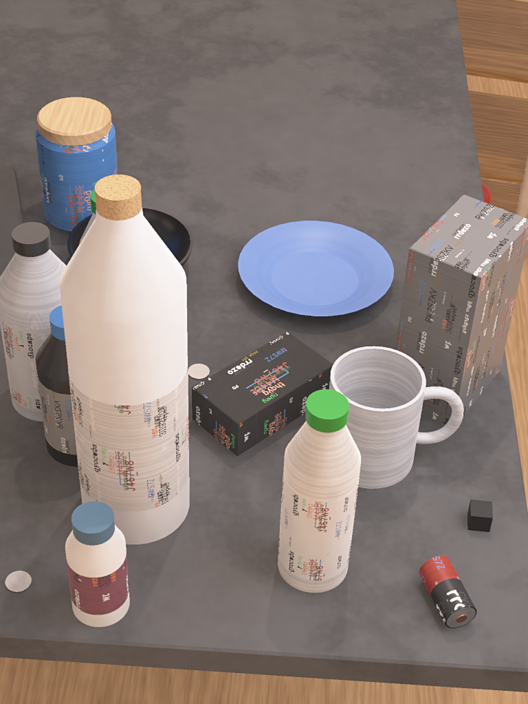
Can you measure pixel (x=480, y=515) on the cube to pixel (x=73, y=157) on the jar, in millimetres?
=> approximately 540 mm
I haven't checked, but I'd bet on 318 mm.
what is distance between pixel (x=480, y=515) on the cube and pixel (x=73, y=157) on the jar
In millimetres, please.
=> approximately 540 mm
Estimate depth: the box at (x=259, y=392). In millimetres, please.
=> approximately 1041 mm
